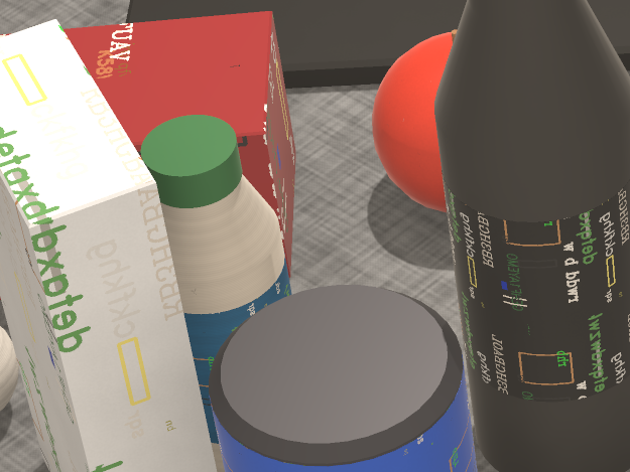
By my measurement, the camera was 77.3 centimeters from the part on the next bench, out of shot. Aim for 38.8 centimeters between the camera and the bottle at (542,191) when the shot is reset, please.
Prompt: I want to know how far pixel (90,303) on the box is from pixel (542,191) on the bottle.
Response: 13.8 centimeters.

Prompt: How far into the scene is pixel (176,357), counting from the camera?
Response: 85.5 centimeters.

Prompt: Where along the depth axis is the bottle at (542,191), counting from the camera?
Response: 86 centimeters.

